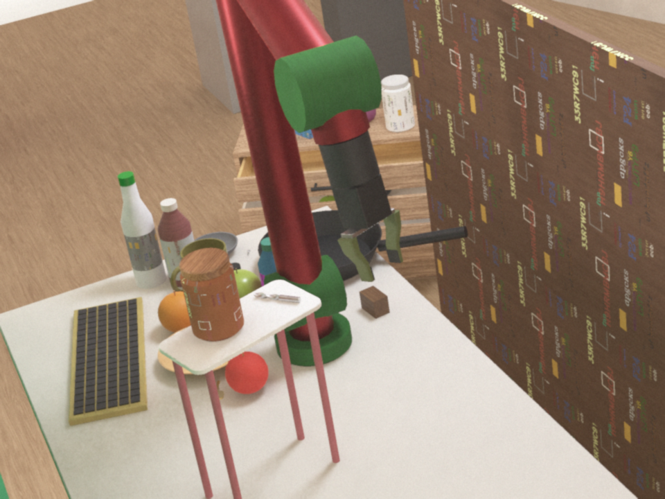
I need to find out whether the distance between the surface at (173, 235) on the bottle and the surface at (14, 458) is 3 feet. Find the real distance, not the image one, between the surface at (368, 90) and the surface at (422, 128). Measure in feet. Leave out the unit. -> 3
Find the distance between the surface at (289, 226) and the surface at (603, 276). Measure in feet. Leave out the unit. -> 2
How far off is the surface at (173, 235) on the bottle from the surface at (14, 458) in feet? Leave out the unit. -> 4
